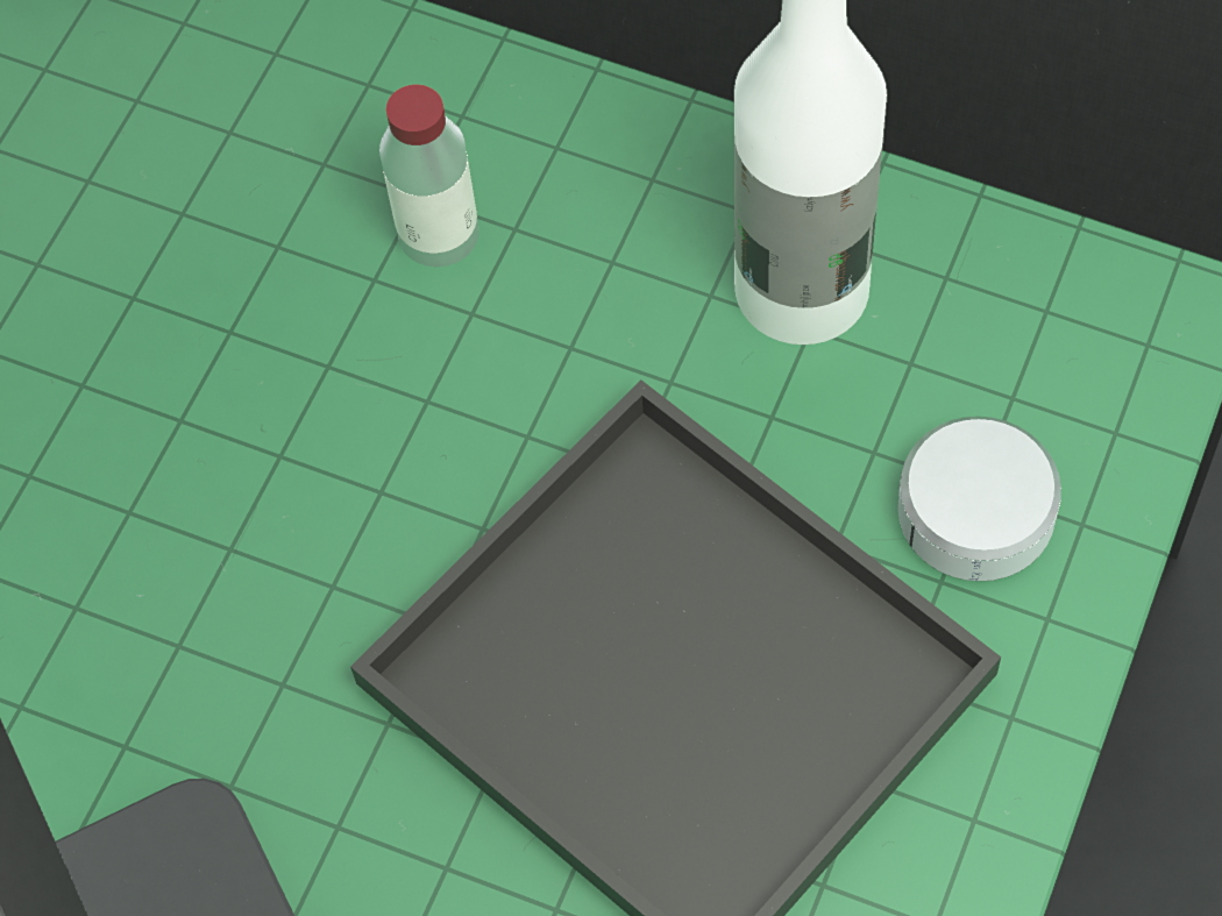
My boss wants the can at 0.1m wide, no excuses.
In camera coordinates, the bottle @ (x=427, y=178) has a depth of 1.38m.
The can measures 0.08m across.
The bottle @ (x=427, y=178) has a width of 0.04m.
